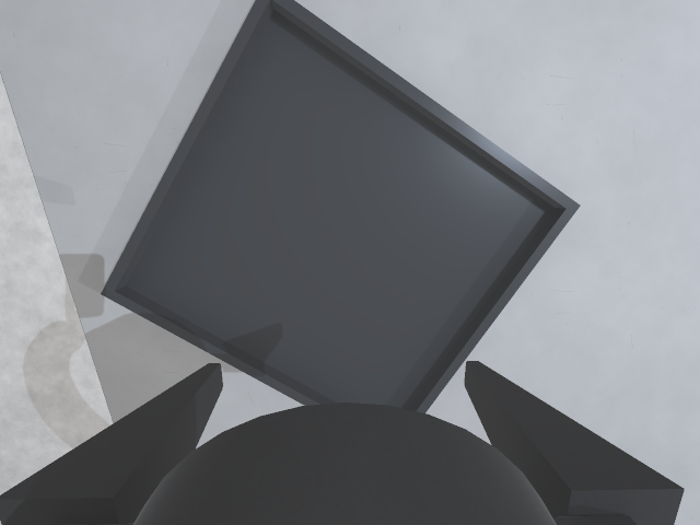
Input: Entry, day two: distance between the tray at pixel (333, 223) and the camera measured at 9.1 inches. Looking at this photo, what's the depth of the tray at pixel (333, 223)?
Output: 9.1 inches.
